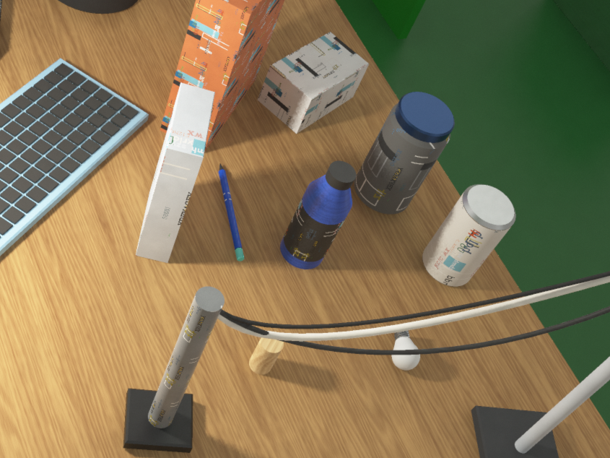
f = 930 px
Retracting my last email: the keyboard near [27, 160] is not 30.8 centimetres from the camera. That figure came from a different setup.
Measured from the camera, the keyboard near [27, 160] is 101.7 centimetres away.
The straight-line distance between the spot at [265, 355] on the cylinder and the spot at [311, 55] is 44.5 centimetres.
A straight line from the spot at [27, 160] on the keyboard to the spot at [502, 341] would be 54.7 centimetres long.
